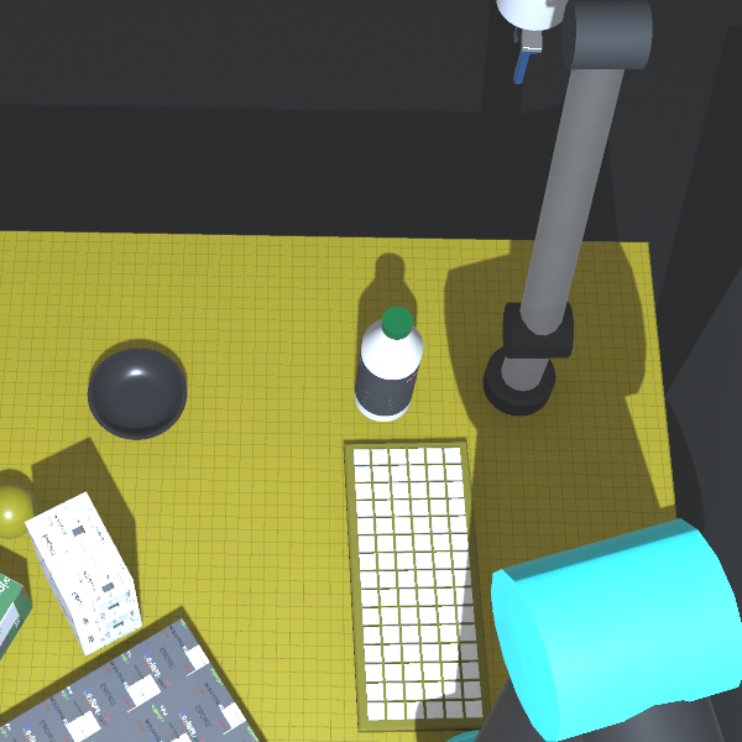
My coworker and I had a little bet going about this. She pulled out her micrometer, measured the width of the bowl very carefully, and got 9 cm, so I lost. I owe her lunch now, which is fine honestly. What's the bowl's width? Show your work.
Physical span = 9.0 cm (given)
There's nothing to calculate: the width is 9.0 cm.
